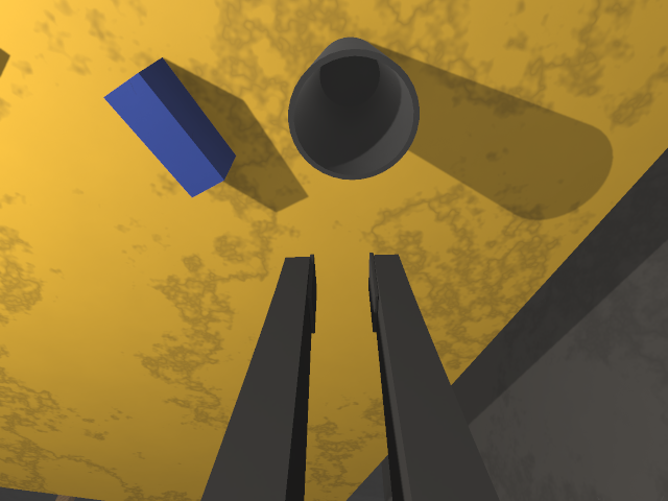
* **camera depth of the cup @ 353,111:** 277 millimeters
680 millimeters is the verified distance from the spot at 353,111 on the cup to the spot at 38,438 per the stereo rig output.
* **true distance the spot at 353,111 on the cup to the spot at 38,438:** 680 millimeters
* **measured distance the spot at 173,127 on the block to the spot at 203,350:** 289 millimeters
